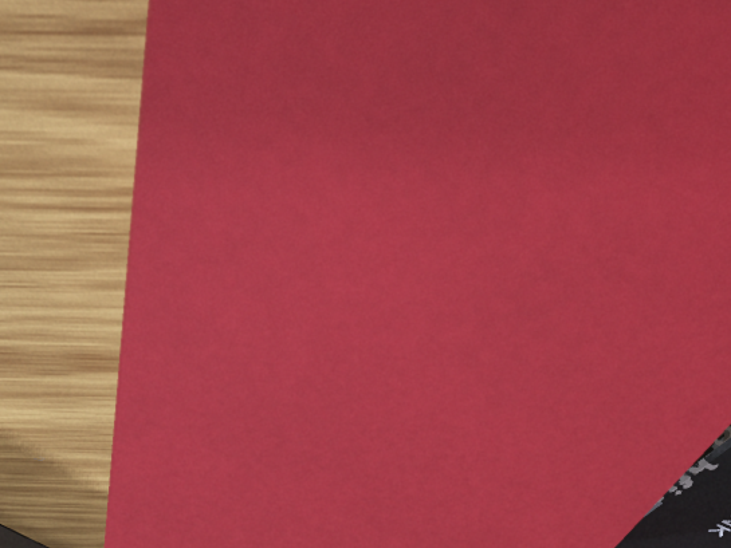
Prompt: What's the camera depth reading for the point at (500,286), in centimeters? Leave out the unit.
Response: 3.1

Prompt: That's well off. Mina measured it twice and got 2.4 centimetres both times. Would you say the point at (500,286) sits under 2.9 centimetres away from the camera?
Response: Yep.

